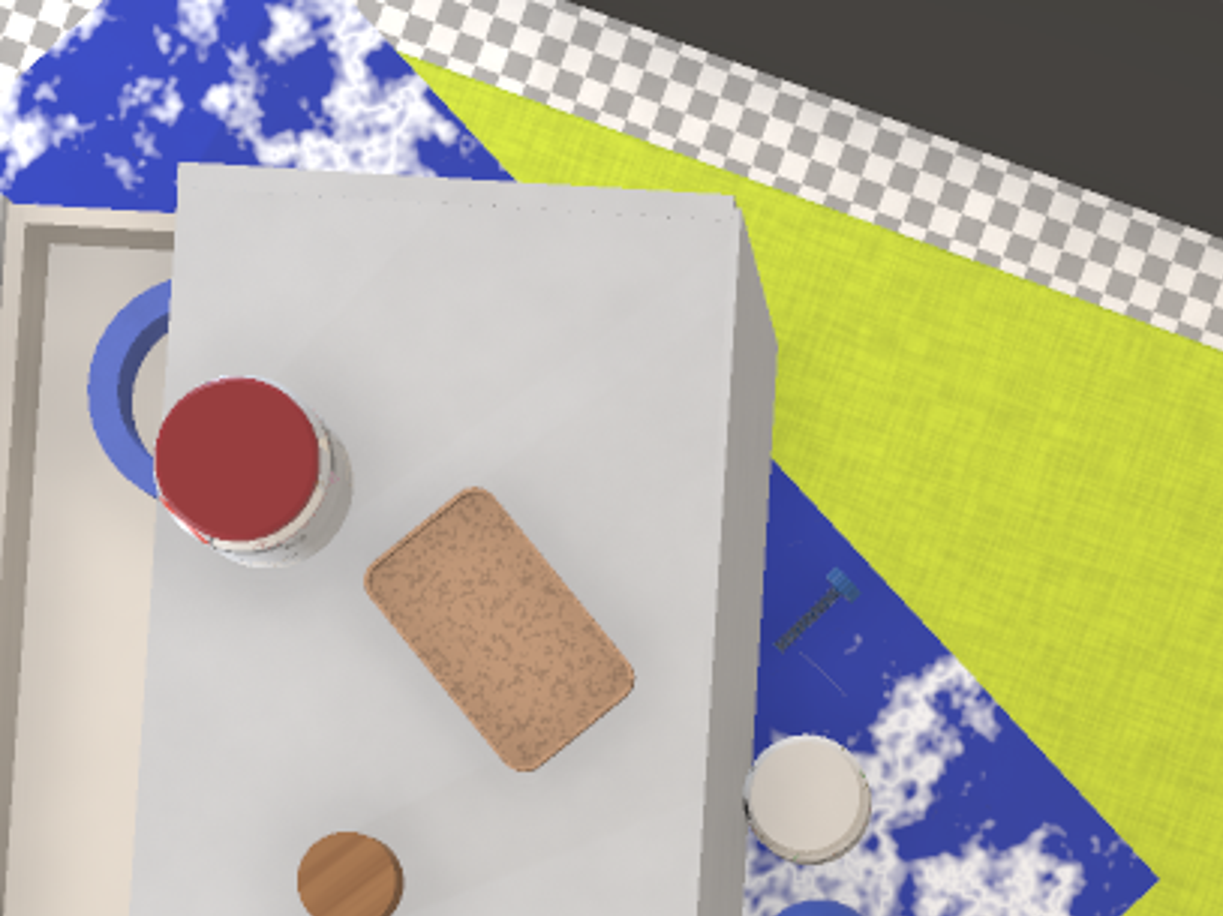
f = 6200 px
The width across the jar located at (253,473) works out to 0.07 meters.
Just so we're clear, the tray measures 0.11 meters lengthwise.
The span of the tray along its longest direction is 0.11 meters.
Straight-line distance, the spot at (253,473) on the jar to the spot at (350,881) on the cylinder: 0.18 meters.
